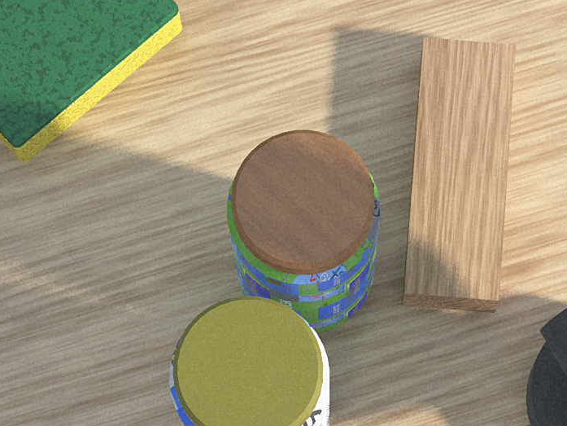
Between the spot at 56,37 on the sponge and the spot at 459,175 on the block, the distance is 0.202 metres.
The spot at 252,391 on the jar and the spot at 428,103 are 0.206 metres apart.
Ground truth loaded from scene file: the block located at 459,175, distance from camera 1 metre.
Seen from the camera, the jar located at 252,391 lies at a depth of 0.871 metres.
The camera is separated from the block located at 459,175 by 1 metre.
